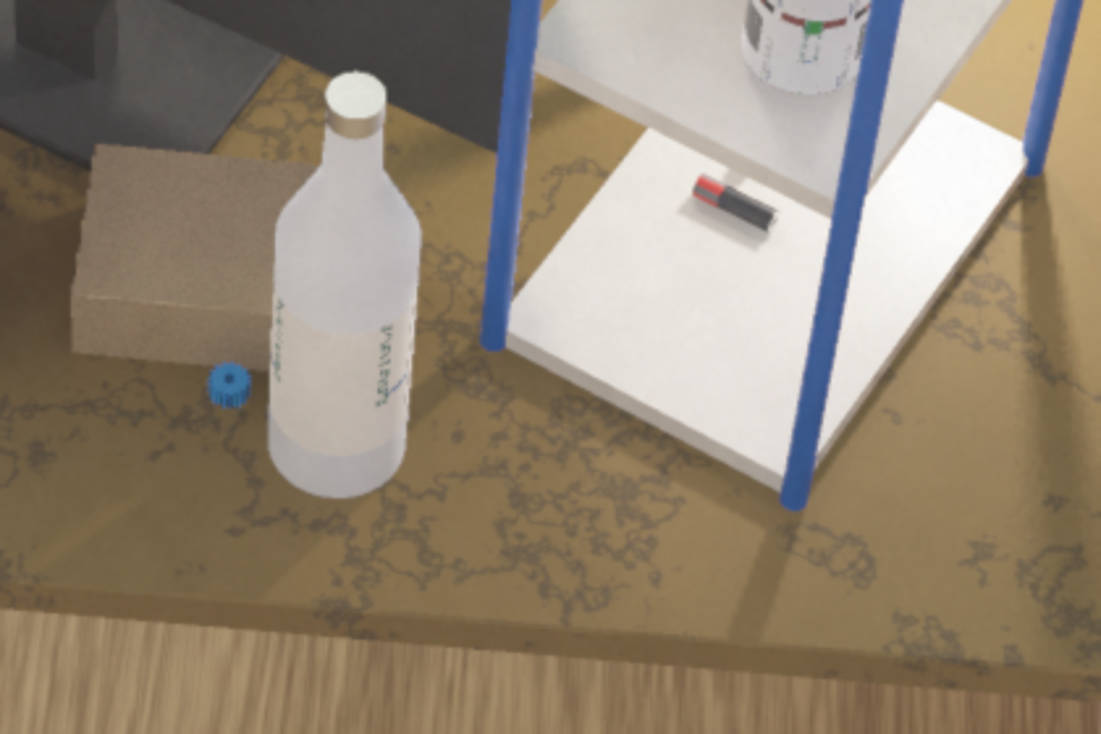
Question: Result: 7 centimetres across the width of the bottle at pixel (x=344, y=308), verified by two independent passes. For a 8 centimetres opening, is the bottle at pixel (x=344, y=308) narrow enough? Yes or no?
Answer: Yes

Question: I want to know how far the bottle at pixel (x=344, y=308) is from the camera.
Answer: 233 centimetres

